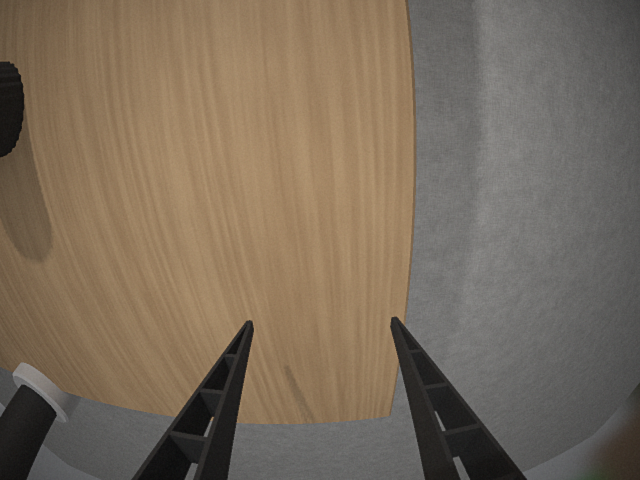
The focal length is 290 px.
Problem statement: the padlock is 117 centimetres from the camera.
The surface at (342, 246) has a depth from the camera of 13 centimetres.
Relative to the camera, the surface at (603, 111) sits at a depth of 66 centimetres.
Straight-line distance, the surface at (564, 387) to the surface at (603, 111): 191 centimetres.
